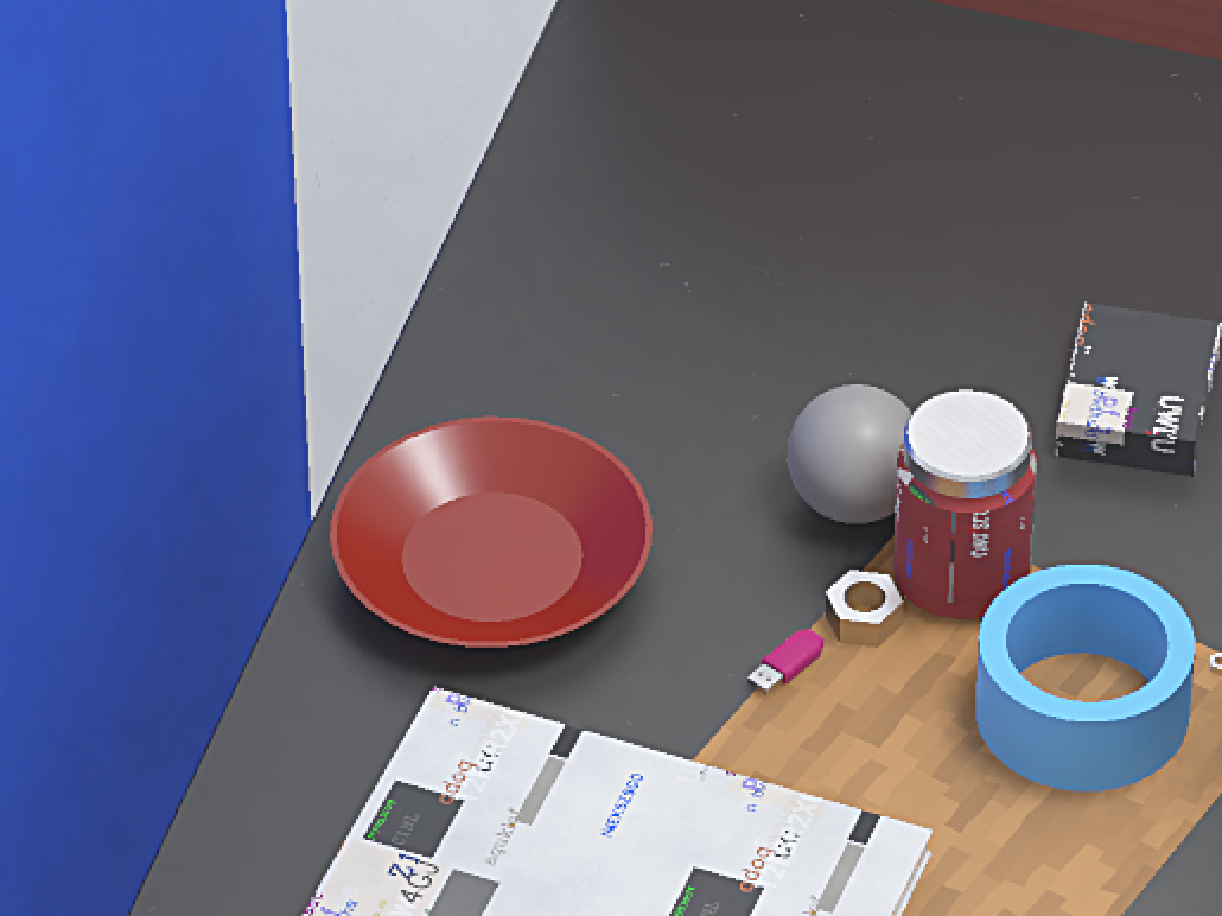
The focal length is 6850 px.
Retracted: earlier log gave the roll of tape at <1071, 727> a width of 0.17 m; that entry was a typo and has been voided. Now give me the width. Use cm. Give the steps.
Depth ≈ 317.5 cm
Opposite edges: (979, 673), (1190, 683)
Span in pixels = √((1190 - 979)² + (683 - 673)²) = 211 px
Real span = depth · span in pixels / focal length = 317.5 · 211 / 6850 = 9.8 cm
